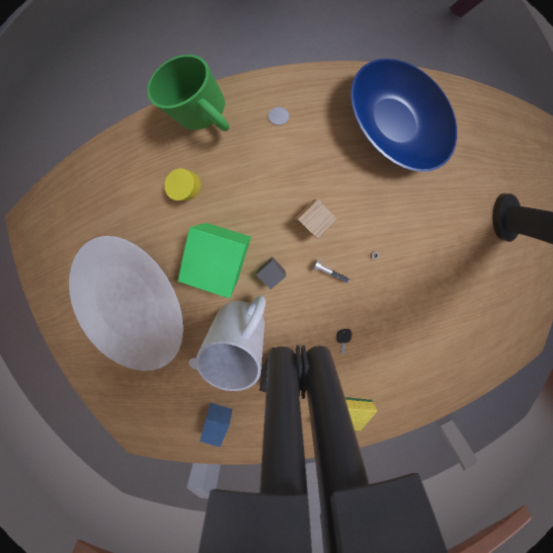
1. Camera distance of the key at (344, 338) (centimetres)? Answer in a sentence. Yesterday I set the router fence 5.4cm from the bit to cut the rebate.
In camera coordinates, the key at (344, 338) has a depth of 33.2cm.
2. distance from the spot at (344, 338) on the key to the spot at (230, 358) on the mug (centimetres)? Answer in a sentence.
The Euclidean distance from the spot at (344, 338) on the key to the spot at (230, 358) on the mug measures 16.9cm.
